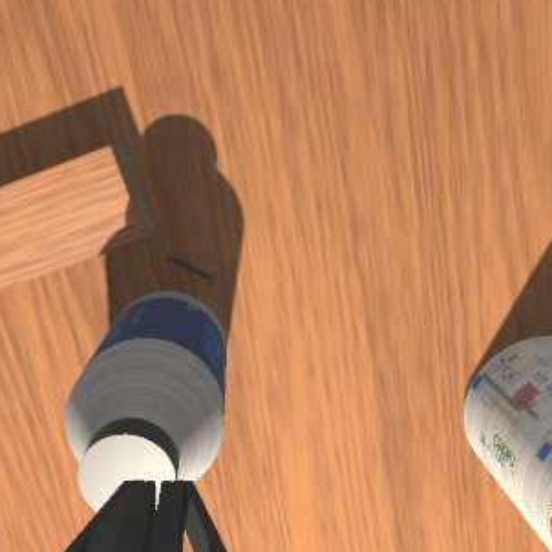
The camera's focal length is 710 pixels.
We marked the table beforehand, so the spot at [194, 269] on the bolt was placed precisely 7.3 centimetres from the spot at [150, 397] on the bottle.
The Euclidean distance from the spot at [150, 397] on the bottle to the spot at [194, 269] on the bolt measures 7.3 centimetres.
